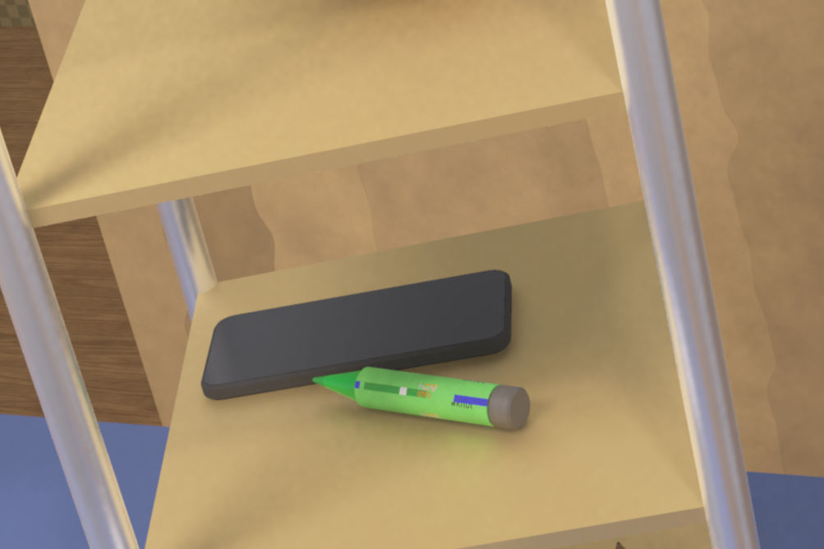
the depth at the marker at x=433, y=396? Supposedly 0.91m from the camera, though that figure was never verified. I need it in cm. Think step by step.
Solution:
Physical size ≈ 1.8 cm
Endpoints: (418, 414), (424, 374)
Size in pixels = √((424 − 418)² + (414 − 374)²) = 40 px
Focal length ≈ 2360 px
Depth = focal length × physical size ÷ size in pixels = 2360 × 1.8 ÷ 40 = 106.2 cm
